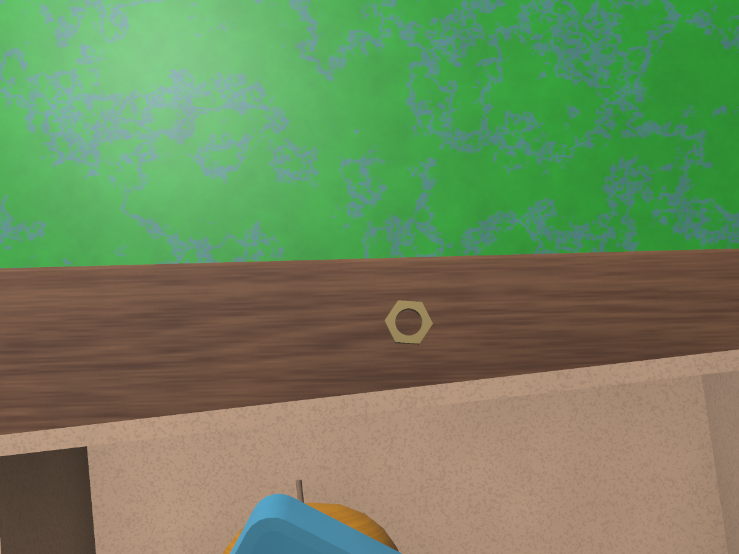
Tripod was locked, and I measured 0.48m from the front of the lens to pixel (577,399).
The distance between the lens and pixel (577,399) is 0.48m.
